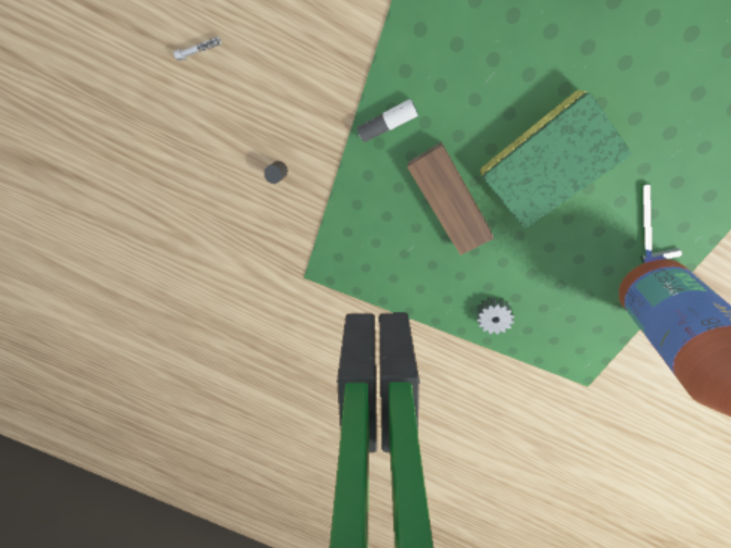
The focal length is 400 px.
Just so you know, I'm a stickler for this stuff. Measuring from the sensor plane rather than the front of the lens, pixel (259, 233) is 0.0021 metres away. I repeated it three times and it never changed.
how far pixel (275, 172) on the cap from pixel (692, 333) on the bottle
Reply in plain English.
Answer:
Roughly 0.351 metres.
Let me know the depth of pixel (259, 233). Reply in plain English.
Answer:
I think there's been a mix-up: it looks like 0.417 metres, not 0.0021 metres.
